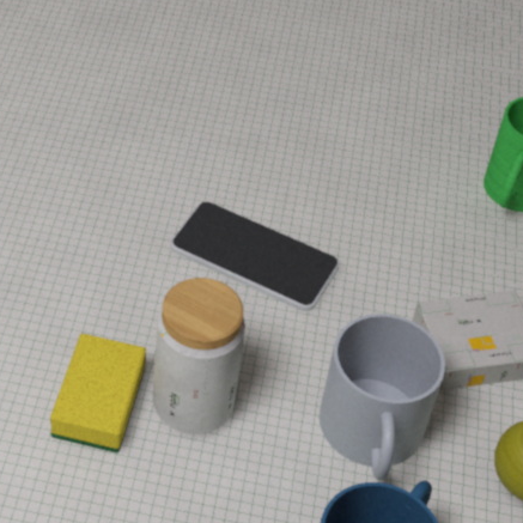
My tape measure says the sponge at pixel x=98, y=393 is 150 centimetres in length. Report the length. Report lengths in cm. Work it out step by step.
150 centimetres can't be right, so I'll go by the picture.
Distance from the camera ~ 111.1 cm
Endpoints: (81, 444), (114, 340)
Apparent span = sqrt((114 - 81)**2 + (444 - 340)**2) = 109 px
Focal length ~ 1320 px
Actual span = distance from the camera * apparent span / focal length = 111.1 * 109 / 1320 = 9.2 cm
